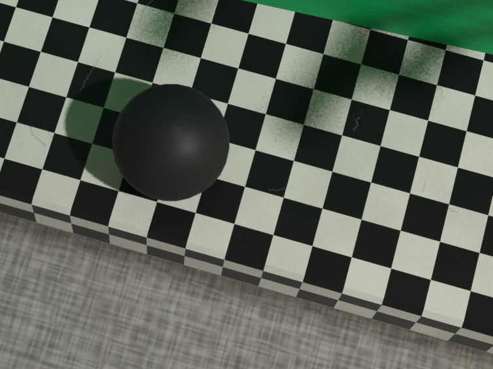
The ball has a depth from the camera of 501 millimeters.
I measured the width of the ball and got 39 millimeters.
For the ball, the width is 39 millimeters.
